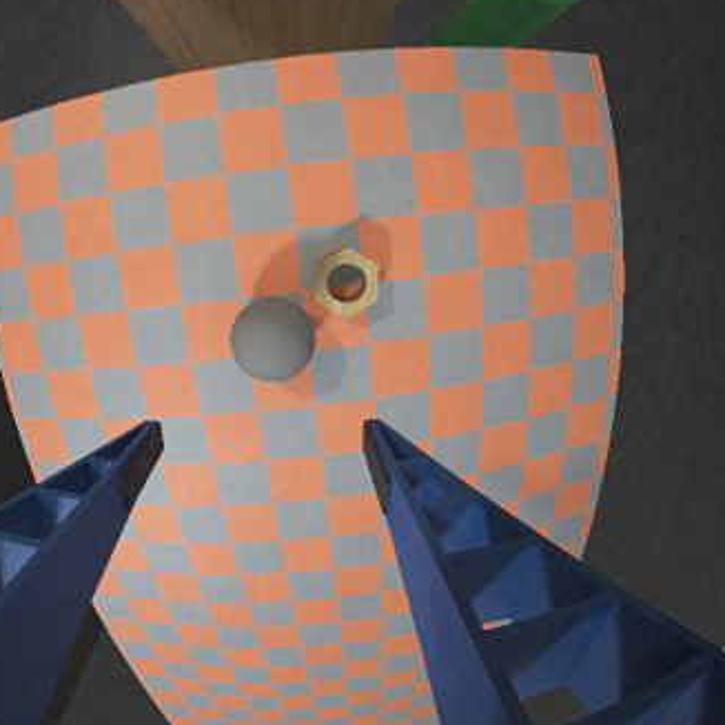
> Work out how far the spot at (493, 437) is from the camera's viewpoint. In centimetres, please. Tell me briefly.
Its depth is about 34.2 cm.
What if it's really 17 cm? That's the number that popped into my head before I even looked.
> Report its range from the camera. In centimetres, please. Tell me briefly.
Roughly 34.2 cm.
